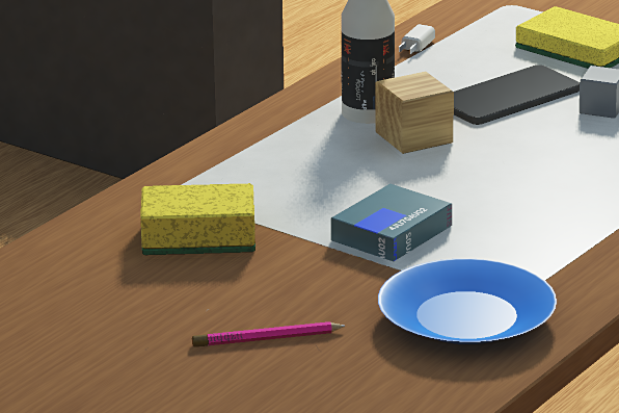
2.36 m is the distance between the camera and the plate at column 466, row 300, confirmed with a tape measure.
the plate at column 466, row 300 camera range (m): 2.36
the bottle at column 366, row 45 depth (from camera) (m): 2.68
